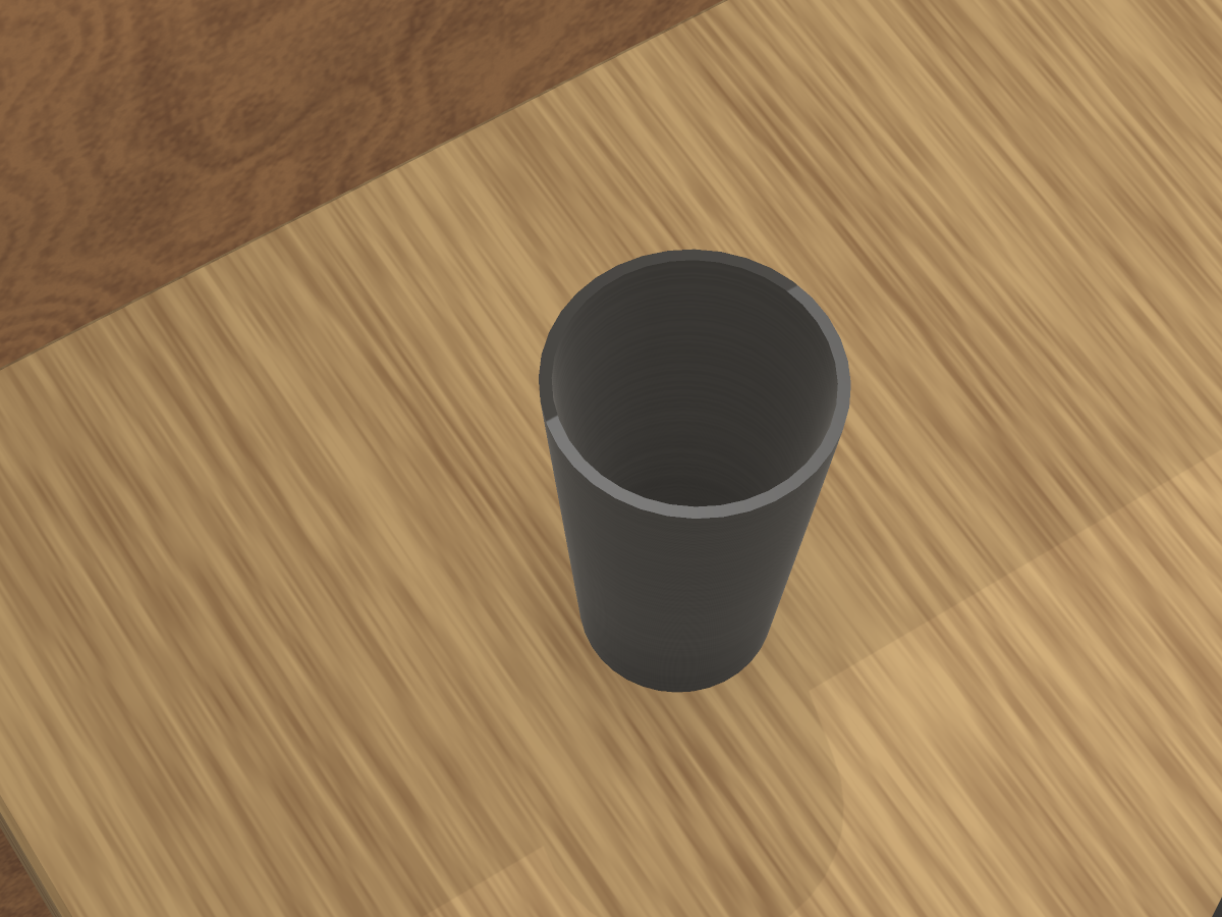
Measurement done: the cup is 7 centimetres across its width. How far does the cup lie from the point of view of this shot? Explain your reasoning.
Actual size ≈ 7.0 cm (your figure)
Edge pixels: (543, 416), (810, 515)
Size in pixels = √((810 − 543)² + (515 − 416)²) = 285 px
Focal length ≈ 3250 px
Distance = focal length × actual size / size in pixels = 3250 × 7.0 / 285 = 79.8 cm
